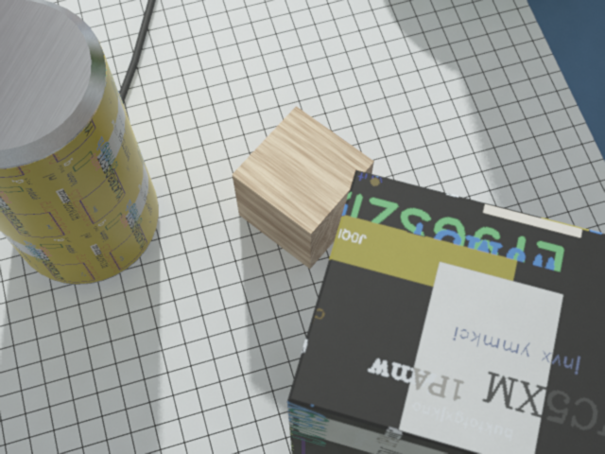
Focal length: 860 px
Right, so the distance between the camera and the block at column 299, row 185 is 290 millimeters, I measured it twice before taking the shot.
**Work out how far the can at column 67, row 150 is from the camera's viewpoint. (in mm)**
229 millimeters

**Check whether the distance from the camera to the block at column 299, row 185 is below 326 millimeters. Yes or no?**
yes

